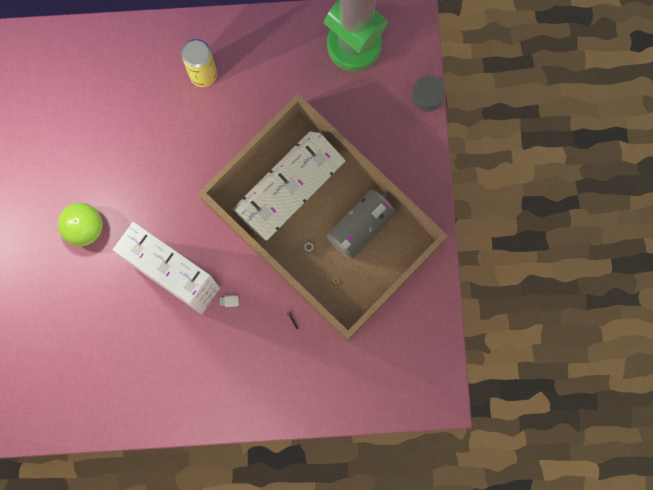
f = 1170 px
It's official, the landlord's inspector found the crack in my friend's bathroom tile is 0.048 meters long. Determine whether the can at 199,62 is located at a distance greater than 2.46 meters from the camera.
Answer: No.
